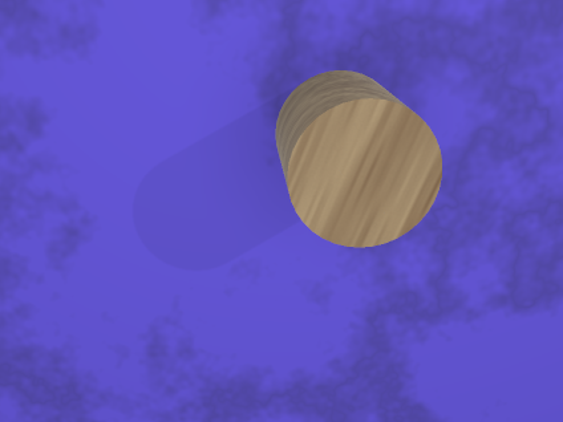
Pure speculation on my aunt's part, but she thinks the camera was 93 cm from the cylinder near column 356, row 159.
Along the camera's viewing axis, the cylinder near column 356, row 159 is 22.6 cm out.
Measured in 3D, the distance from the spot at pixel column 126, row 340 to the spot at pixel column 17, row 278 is 5.7 cm.
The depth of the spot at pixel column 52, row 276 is 29.9 cm.
